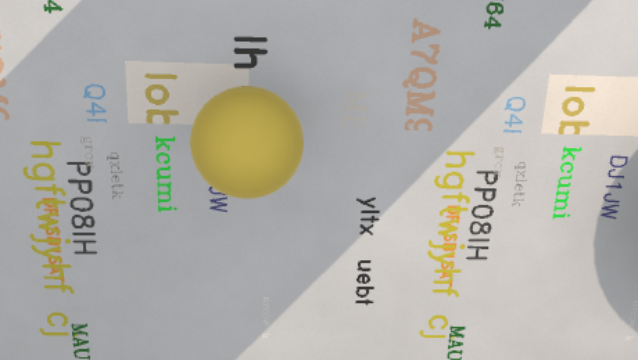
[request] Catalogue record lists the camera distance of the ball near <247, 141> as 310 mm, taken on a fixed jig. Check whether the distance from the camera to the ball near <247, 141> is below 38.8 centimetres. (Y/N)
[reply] Y
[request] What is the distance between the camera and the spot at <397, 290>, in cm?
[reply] 38.2 centimetres
